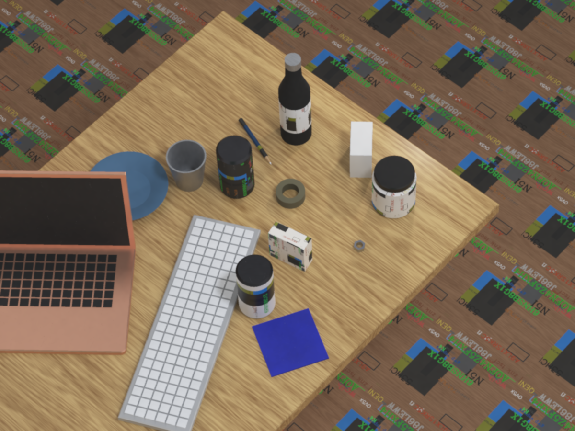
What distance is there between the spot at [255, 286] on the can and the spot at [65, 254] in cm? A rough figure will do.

40

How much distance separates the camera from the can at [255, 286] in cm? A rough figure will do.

317

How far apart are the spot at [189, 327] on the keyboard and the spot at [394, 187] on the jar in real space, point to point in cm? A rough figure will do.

45

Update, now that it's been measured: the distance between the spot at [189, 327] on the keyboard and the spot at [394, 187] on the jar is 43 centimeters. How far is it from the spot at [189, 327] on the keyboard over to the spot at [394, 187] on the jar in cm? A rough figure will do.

43

